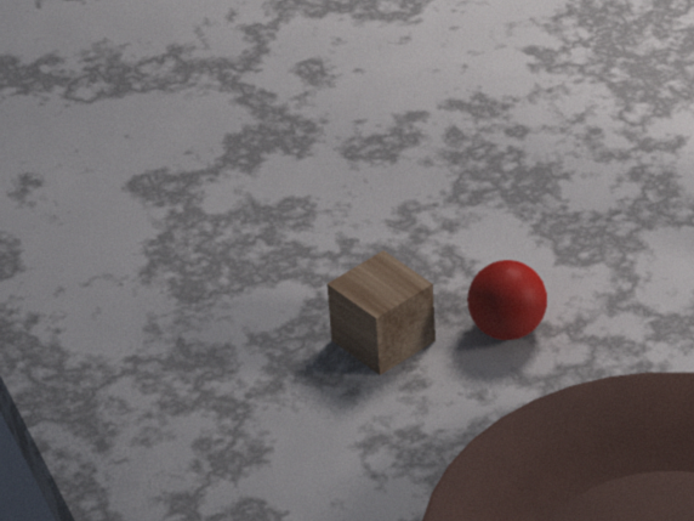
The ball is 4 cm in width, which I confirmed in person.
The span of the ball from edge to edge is 4 cm.
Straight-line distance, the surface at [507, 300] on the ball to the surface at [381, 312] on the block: 6 cm.
